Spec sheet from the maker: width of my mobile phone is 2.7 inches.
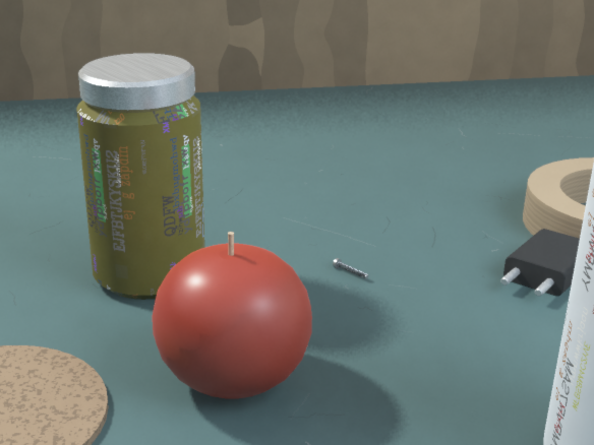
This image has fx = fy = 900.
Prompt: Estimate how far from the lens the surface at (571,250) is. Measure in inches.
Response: Approximately 19.9 inches.

